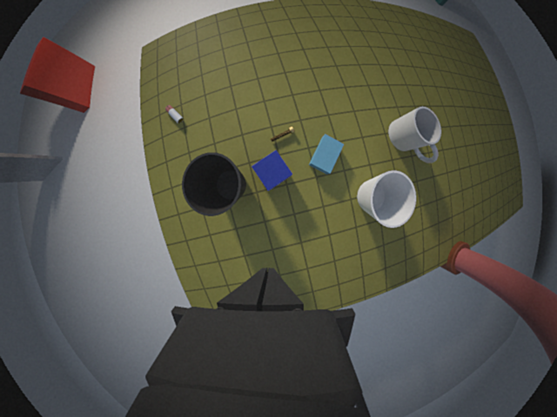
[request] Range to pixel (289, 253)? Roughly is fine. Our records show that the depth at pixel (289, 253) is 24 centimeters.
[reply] 24 centimeters
